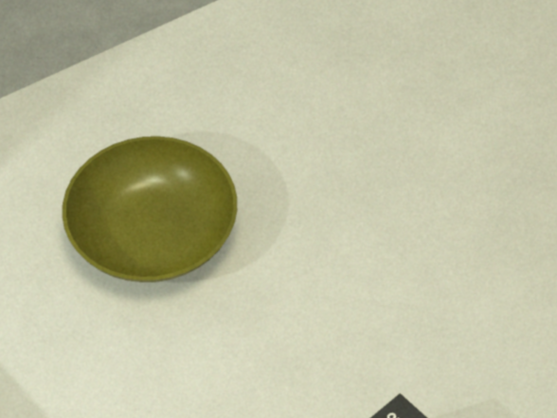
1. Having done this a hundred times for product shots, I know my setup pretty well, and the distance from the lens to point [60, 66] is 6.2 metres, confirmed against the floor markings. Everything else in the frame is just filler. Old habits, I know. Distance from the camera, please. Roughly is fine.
6.2 metres
